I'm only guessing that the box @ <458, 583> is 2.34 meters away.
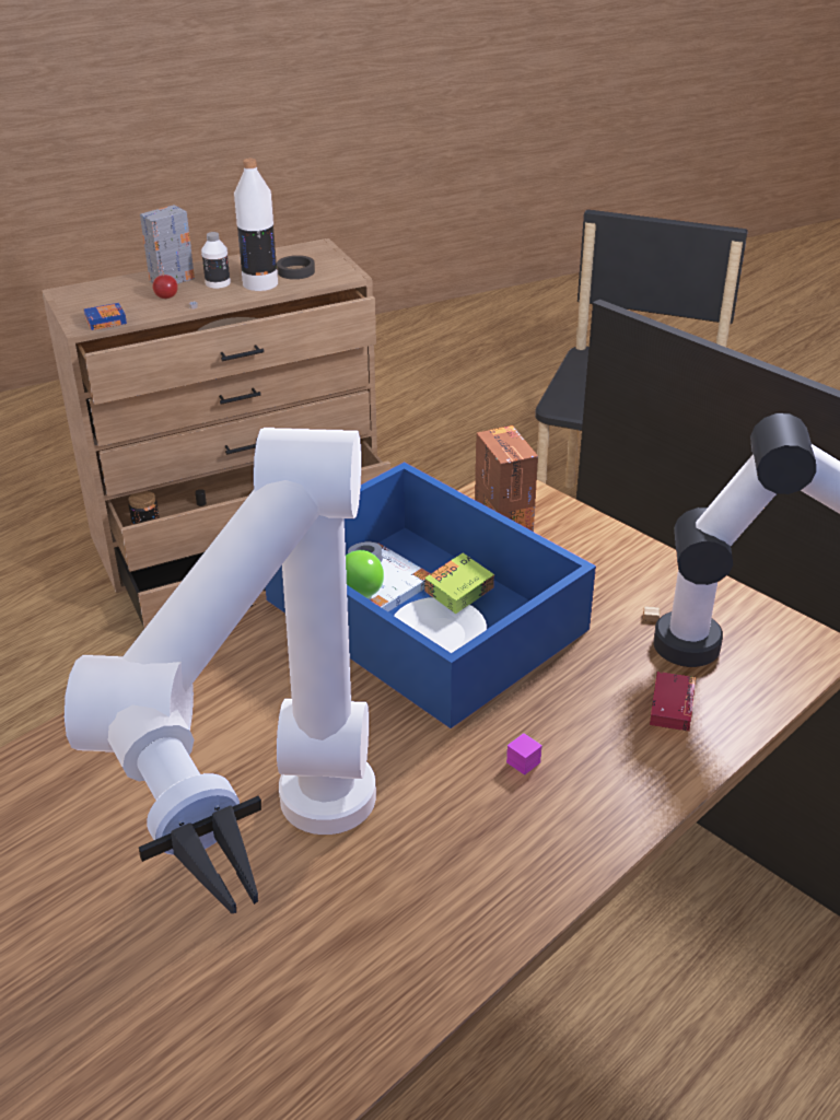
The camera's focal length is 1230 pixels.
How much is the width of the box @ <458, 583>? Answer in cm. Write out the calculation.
Distance from the camera ≈ 187.3 cm
Edge pixels: (436, 598), (482, 566)
Apparent size = √((482 - 436)² + (598 - 566)²) = 56 px
True size = distance from the camera × apparent size / focal length = 187.3 × 56 / 1230 = 8.5 cm
